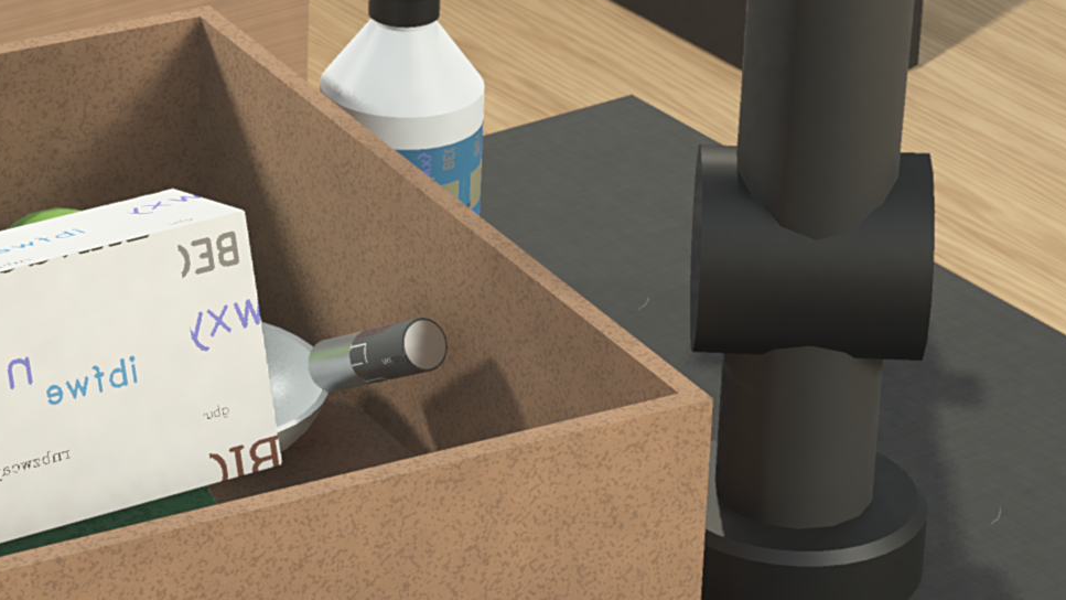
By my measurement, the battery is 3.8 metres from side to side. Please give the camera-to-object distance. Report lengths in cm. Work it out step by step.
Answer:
3.8 metres can't be right, so I'll go by the picture.
True size ~ 2.1 cm
Edges: (371, 328), (383, 381)
Apparent size = sqrt((383 - 371)**2 + (381 - 328)**2) = 54 px
Focal length ~ 4650 px
Depth = focal length * true size / apparent size = 4650 * 2.1 / 54 = 180.8 cm
